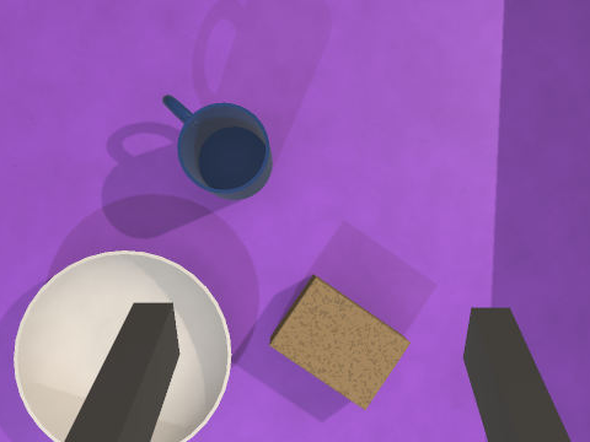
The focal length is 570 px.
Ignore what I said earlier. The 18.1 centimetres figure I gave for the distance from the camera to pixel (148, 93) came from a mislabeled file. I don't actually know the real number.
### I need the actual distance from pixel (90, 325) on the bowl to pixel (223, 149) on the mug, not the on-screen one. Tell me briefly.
approx 20.4 centimetres

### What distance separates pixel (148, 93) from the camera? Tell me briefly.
Close to 55.1 centimetres.

